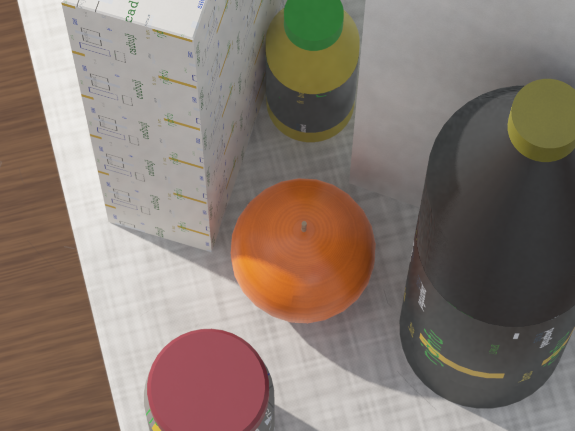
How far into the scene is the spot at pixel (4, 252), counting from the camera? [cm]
Looks like 205.6 cm.
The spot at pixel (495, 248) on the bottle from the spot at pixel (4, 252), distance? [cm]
113.7 cm or so.
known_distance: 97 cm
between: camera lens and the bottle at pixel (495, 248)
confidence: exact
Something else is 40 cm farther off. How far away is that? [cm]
It works out to 137 cm.
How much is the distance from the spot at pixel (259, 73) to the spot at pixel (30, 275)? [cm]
87.8 cm
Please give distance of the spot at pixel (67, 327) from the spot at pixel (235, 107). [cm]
I get 91.1 cm.
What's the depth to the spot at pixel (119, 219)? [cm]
The depth is 121.8 cm.
